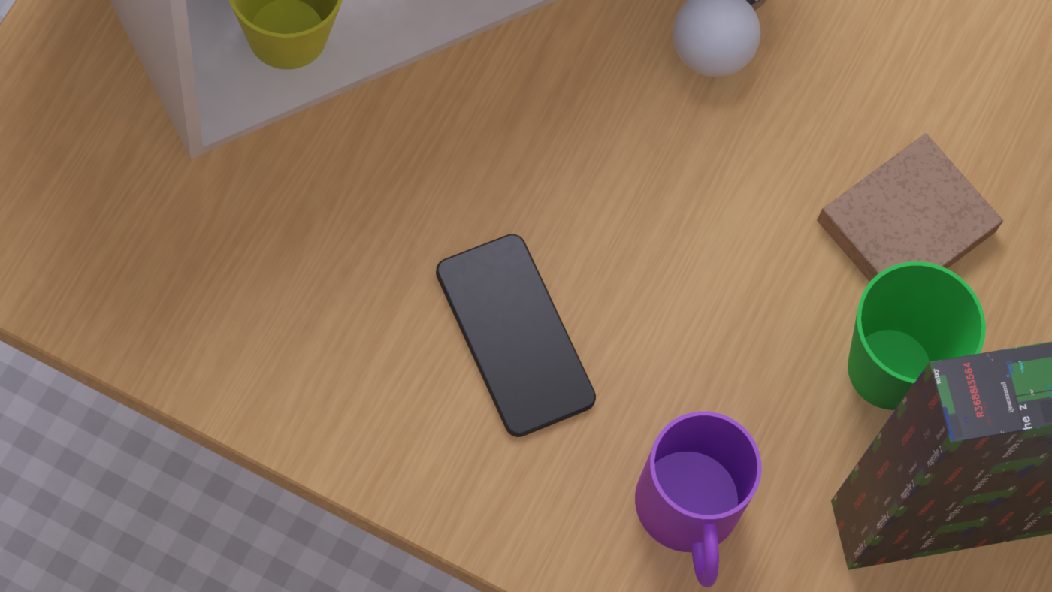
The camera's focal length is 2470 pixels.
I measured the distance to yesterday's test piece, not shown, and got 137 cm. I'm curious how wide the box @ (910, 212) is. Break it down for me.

Depth: about 185.4 cm
Opposite edges: (853, 262), (965, 177)
Size in pixels = sqrt((965 - 853)^2 + (262 - 177)^2) = 141 px
Physical size = depth * size in pixels / focal length = 185.4 * 141 / 2470 = 10.6 cm
